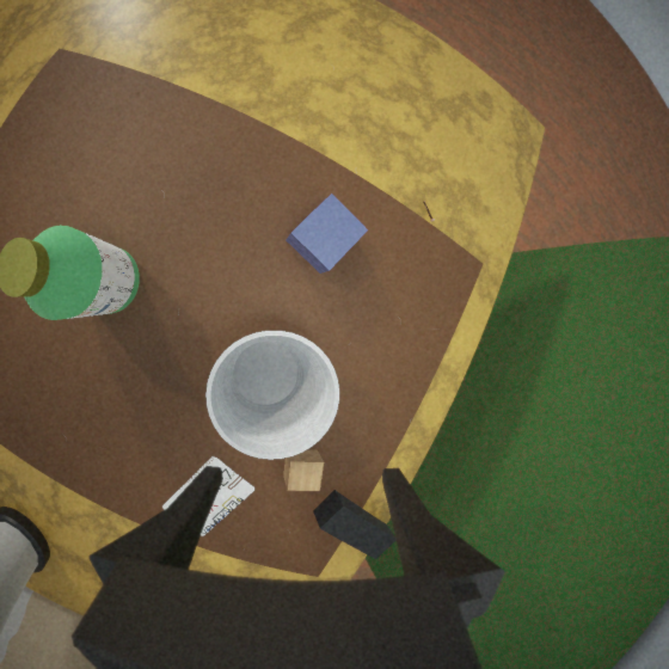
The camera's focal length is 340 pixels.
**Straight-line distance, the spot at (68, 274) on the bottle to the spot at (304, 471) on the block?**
Estimated: 238 mm.

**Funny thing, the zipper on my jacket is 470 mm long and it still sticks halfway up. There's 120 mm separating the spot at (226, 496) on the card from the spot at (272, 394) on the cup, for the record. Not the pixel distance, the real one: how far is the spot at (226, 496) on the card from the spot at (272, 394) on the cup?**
I get 120 mm.

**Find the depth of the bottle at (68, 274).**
It's 147 mm away.

